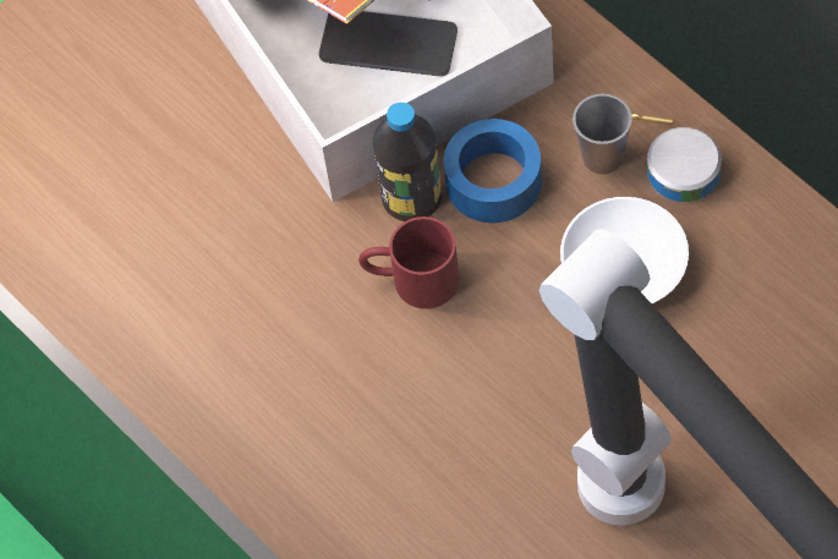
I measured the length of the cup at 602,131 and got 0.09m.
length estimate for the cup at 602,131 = 0.09m
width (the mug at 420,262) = 0.09m
